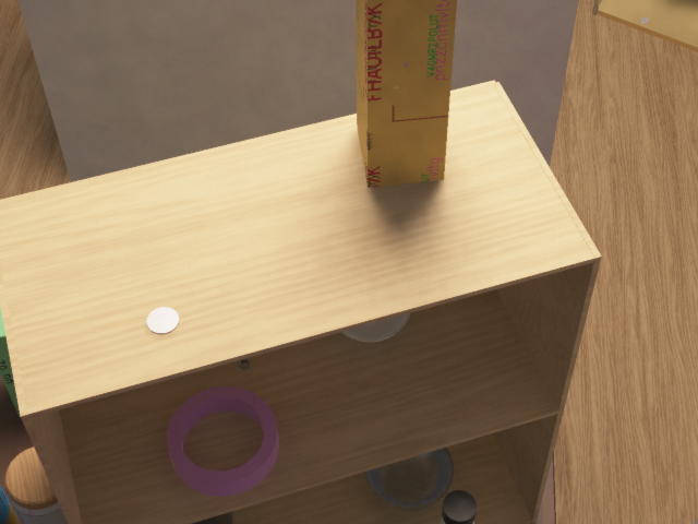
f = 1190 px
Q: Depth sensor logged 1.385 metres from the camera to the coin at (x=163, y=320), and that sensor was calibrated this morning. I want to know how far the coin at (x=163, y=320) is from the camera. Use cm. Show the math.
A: Depth = 138.5 cm (given)
So the depth is 138.5 cm.
